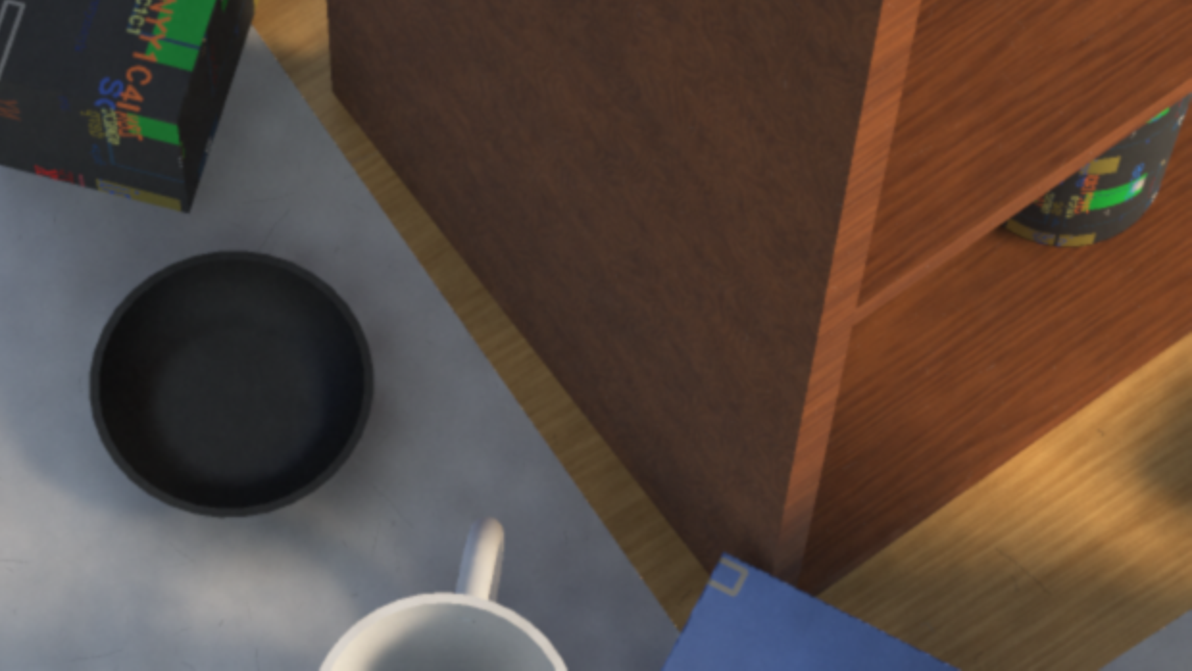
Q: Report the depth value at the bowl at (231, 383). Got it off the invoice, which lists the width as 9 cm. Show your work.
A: Physical span: about 9.0 cm (as stated)
Endpoints: (89, 383), (372, 383)
Span in pixels = 372 - 89 = 283 px
Focal length: about 4610 px
Distance from the camera = focal length * physical span / span in pixels = 4610 * 9.0 / 283 = 146.6 cm
